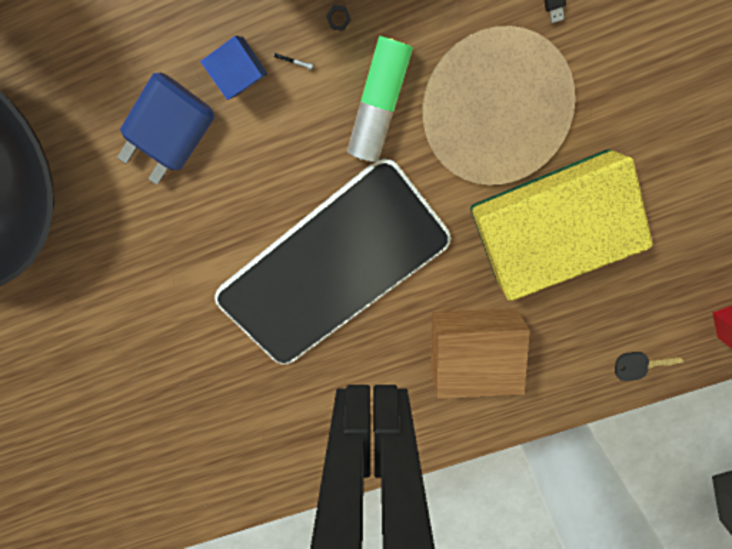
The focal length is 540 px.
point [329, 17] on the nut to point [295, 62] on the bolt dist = 0.032 m
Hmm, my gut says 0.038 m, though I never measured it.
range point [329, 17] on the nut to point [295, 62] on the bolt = 0.032 m
